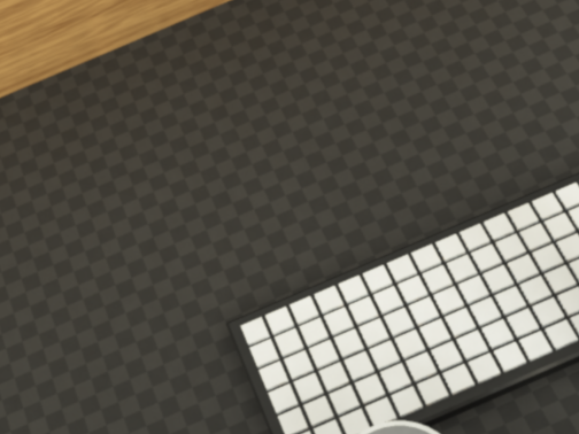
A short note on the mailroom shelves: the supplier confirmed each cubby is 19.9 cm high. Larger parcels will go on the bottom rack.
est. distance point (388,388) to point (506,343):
8.6 cm
